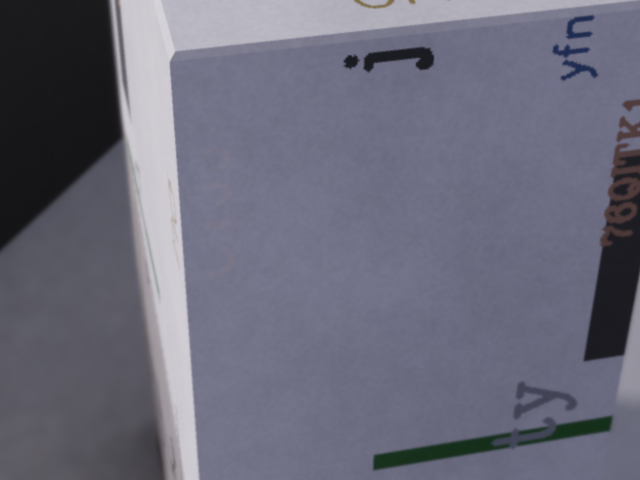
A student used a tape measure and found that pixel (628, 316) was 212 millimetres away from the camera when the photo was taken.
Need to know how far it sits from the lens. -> 212 millimetres
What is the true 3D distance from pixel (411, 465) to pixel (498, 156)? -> approx. 59 millimetres
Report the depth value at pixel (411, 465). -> approx. 222 millimetres
